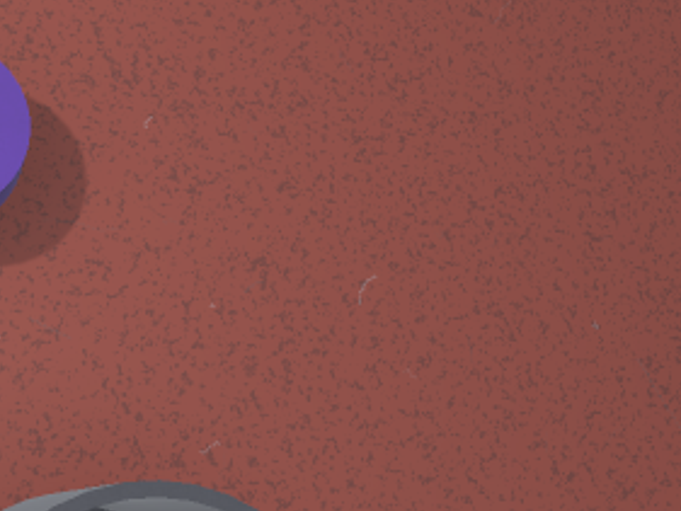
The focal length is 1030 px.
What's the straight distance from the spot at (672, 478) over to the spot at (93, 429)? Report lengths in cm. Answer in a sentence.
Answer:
They're about 18.9 cm apart.
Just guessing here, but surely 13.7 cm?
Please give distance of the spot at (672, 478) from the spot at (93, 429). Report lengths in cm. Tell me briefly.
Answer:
Estimated: 18.9 cm.
